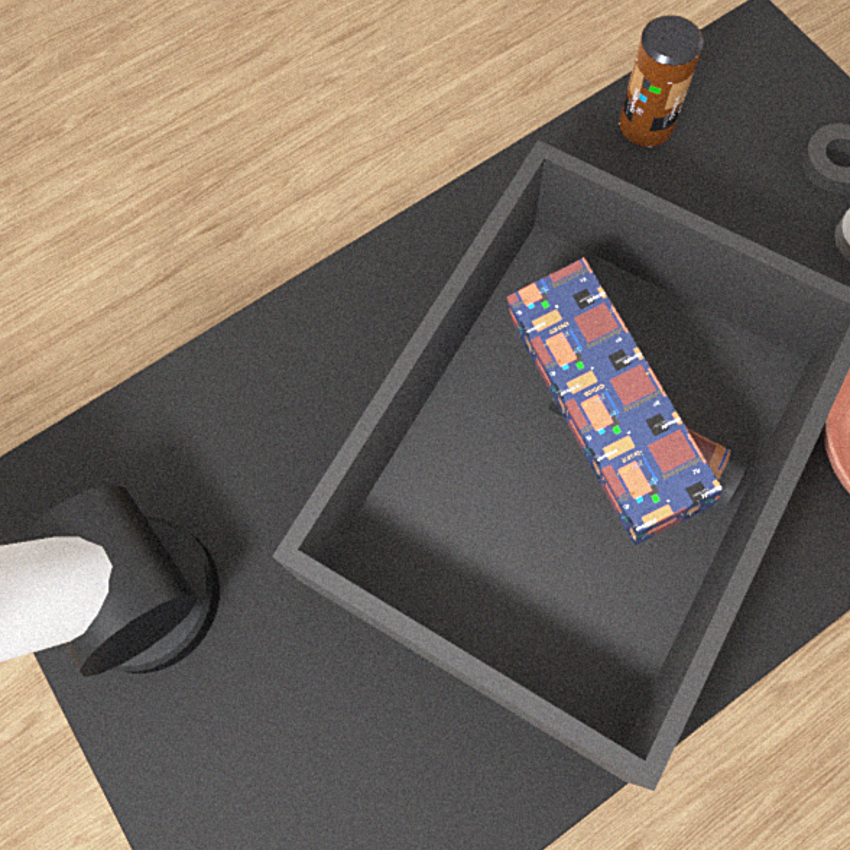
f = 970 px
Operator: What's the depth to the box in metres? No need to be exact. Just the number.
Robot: 0.72
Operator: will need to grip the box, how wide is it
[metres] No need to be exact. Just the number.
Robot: 0.07
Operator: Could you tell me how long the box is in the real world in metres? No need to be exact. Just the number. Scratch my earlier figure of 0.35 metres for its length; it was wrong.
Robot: 0.21
